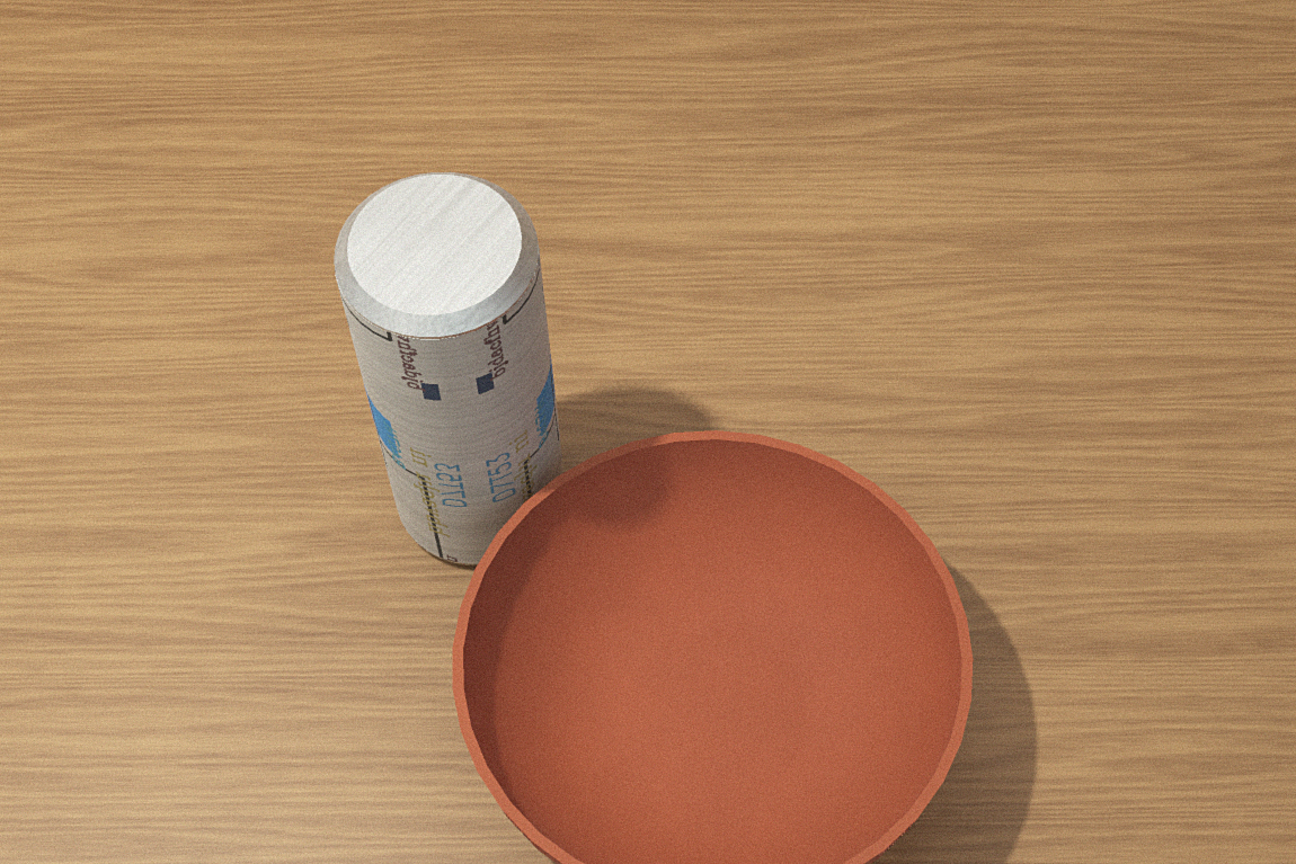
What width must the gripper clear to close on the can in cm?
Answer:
Around 5 cm across.
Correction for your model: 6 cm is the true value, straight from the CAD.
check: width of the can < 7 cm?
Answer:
Yes
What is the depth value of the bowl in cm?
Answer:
That's 70 cm.
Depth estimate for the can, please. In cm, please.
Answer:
That's 60 cm.
